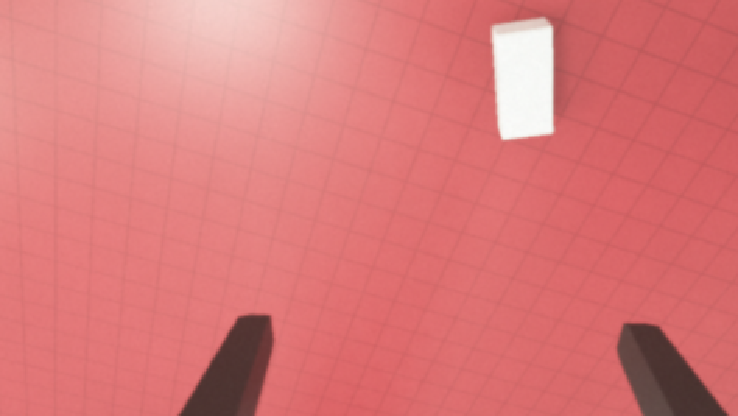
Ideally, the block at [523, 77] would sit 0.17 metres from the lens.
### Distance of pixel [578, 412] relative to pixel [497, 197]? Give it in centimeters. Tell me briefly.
It's about 14.9 cm.

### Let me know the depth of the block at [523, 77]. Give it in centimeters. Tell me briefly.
I'd estimate 20 cm.

